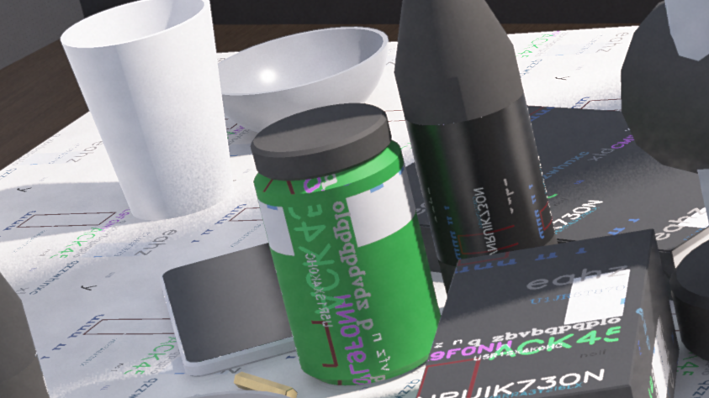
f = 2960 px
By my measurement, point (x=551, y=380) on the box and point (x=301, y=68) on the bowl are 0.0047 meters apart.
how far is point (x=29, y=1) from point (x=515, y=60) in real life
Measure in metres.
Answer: Approximately 4.33 meters
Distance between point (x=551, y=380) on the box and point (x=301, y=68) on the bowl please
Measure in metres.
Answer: 0.0047 meters can't be right. It looks like about 0.71 meters.
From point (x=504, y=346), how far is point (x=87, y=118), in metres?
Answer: Approximately 0.77 meters
